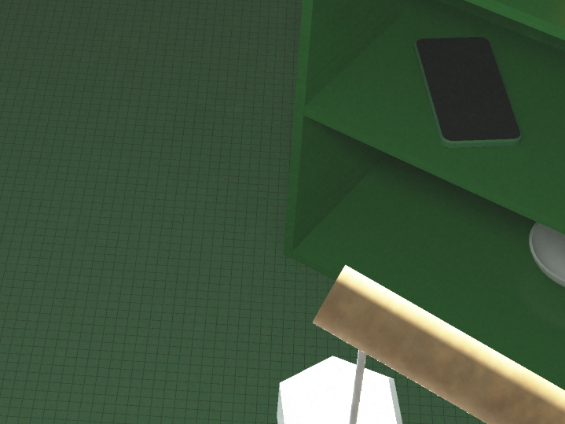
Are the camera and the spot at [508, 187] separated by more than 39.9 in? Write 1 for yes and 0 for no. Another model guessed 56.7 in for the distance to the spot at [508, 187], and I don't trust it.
1
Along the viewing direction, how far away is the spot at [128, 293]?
57.9 in
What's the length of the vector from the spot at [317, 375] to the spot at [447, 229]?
48.7 in
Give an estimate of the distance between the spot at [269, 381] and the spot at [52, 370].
8 in
